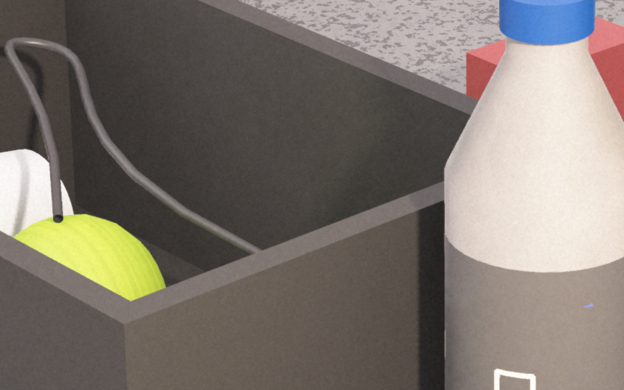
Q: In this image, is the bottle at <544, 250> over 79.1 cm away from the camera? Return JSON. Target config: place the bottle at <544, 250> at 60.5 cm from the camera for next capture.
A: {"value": true}
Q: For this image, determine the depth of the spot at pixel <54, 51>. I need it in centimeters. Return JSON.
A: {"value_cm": 124.7}
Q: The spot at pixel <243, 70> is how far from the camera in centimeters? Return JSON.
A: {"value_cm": 121.2}
